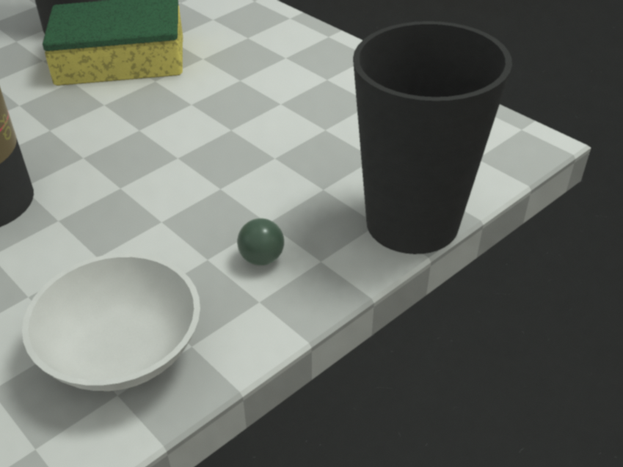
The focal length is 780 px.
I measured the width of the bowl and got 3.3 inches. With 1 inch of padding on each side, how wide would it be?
That comes to 5.3 inches.
